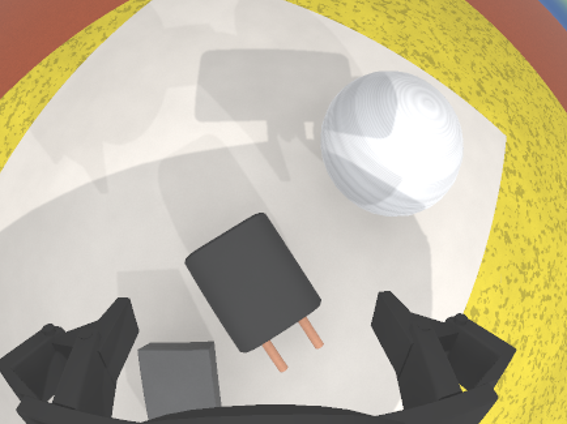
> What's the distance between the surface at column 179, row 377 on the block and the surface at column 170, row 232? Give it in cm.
7
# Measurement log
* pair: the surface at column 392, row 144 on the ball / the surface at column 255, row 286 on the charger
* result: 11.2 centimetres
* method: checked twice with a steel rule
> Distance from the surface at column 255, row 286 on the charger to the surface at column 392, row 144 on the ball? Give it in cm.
11.2
